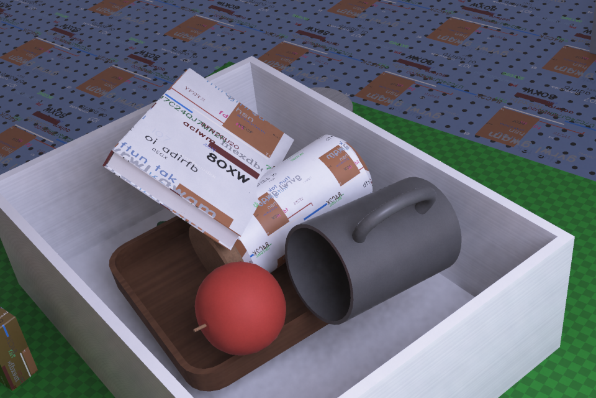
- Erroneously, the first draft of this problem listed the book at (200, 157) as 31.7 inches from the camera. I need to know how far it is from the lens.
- Around 28.4 inches
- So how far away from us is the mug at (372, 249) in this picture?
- Around 24.8 inches
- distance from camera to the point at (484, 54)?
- Around 101.8 inches
